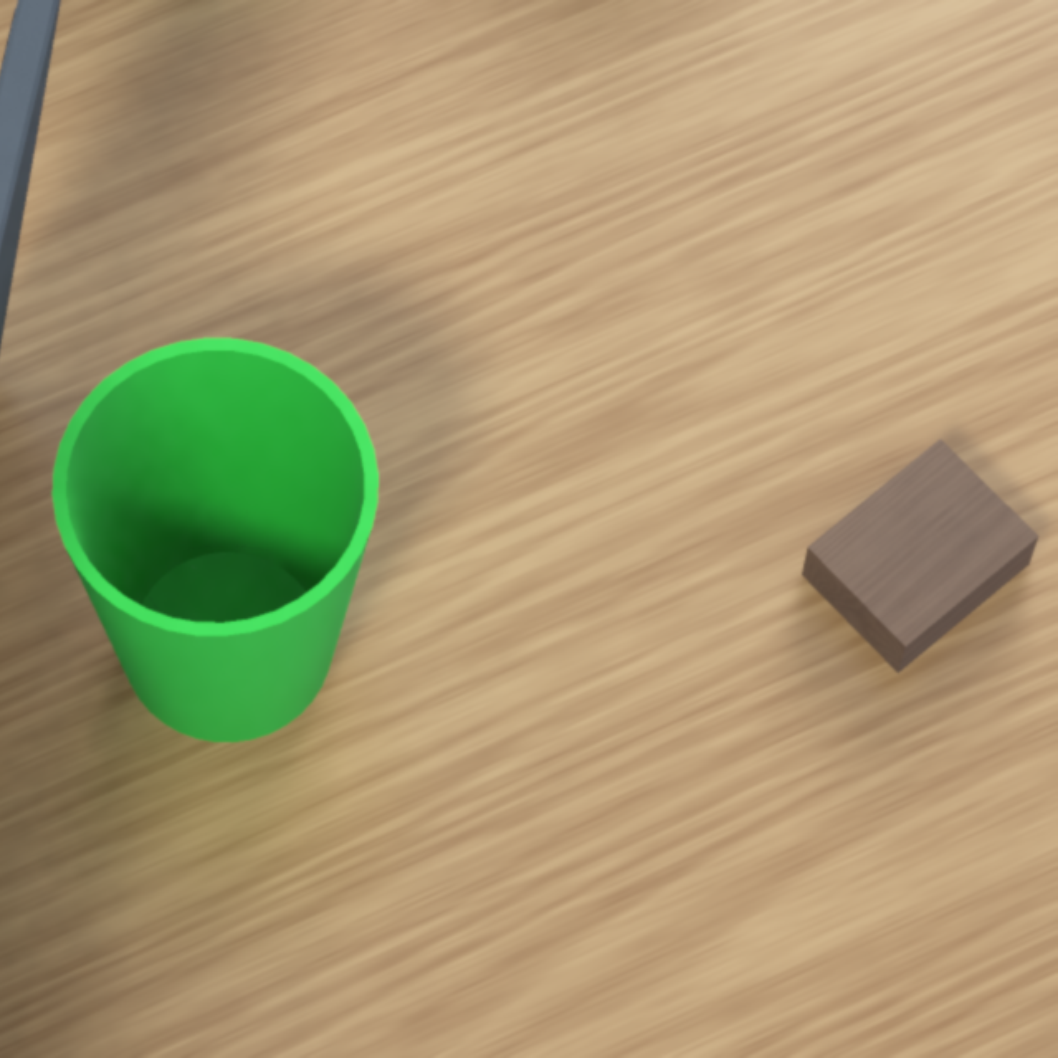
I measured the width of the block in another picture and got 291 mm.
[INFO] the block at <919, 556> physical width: 46 mm
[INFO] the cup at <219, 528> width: 70 mm
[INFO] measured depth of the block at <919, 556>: 1091 mm
